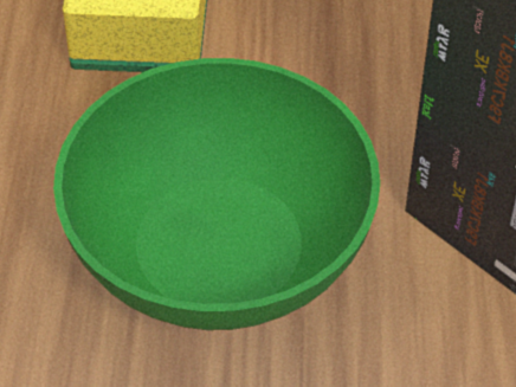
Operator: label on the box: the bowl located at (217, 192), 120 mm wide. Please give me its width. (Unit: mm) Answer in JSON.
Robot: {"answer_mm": 120}
